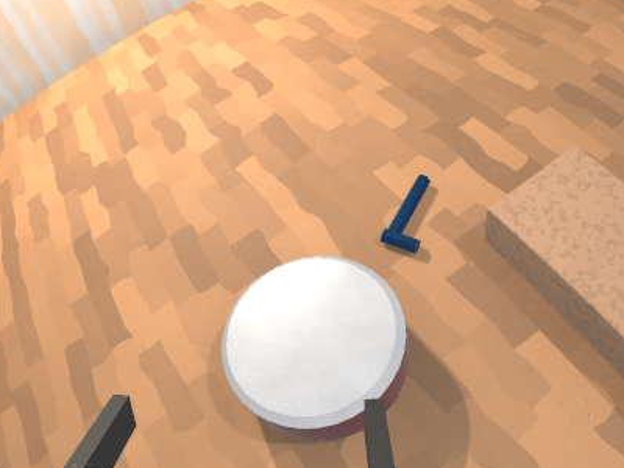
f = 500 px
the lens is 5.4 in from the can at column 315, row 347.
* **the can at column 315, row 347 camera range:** 5.4 in
